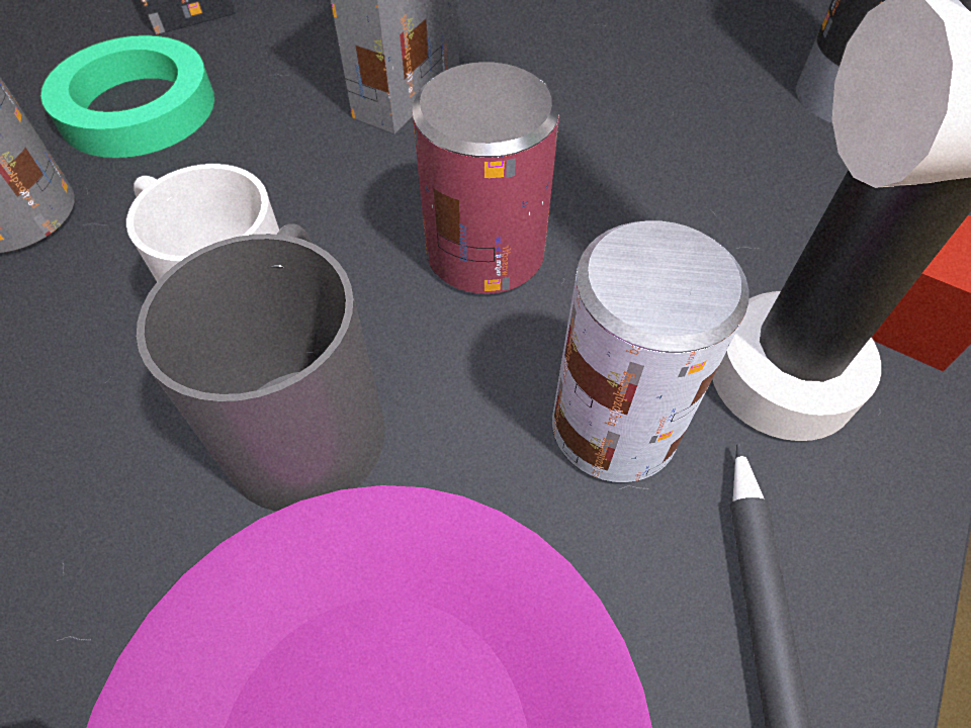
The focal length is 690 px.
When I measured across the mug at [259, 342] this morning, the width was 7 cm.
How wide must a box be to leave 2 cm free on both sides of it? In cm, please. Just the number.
11

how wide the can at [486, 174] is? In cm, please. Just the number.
6.3

